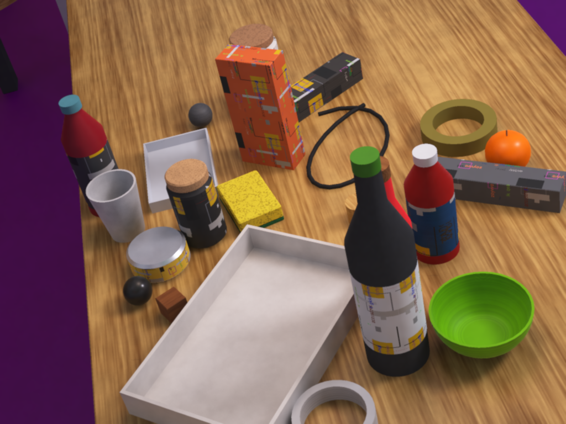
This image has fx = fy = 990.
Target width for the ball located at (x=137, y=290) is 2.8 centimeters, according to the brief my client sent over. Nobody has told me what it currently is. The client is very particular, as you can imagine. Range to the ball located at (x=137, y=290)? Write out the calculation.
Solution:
True size ~ 3.8 cm
Endpoints: (122, 290), (152, 290)
Size in the image = 152 - 122 = 30 px
Distance from the camera = focal length * true size / size in the image = 990 * 3.8 / 30 = 125.4 cm
